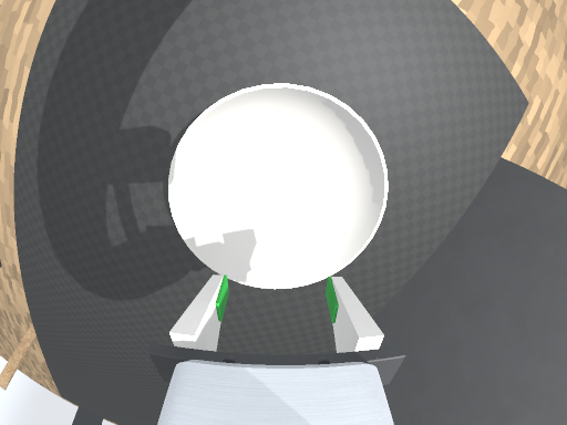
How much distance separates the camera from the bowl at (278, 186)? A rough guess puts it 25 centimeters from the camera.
26 centimeters
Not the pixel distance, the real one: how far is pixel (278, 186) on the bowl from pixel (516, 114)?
34 centimeters
